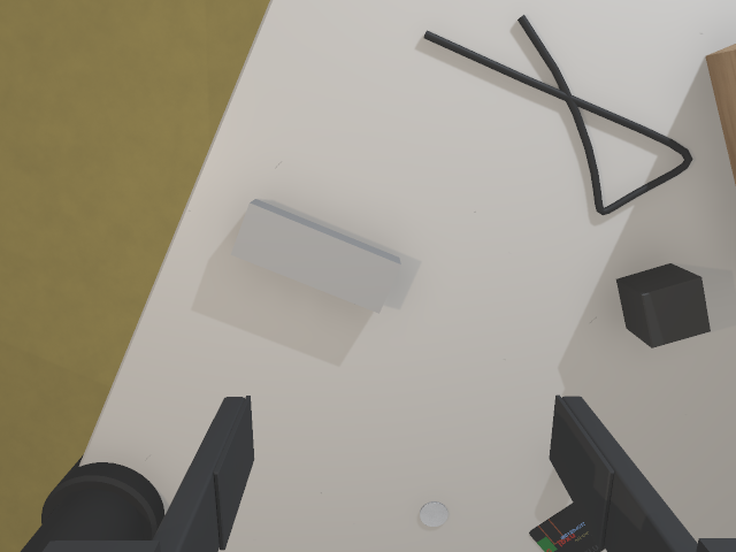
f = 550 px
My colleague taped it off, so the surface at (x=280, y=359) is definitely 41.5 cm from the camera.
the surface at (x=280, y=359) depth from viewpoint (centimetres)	41.5
